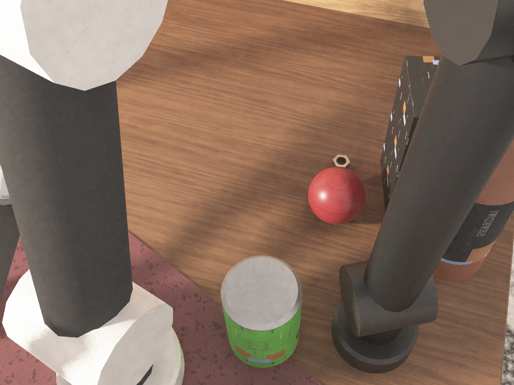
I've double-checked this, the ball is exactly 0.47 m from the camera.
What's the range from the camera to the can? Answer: Approximately 0.373 m
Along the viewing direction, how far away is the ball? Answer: 0.47 m
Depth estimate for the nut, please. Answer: Approximately 0.543 m
